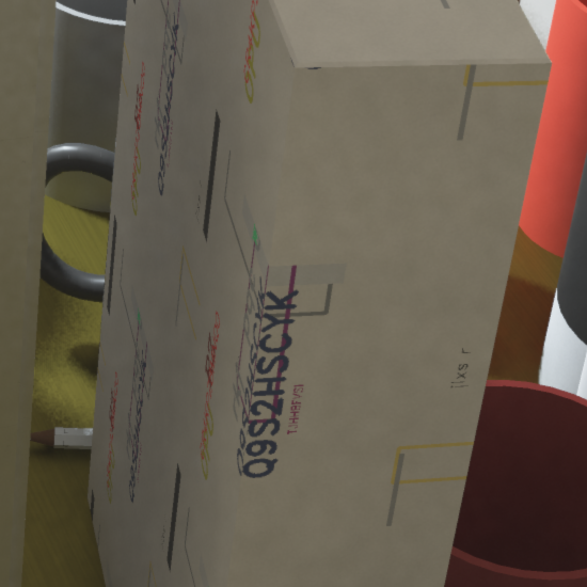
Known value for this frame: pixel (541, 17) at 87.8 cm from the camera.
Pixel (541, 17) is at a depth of 87.8 cm.
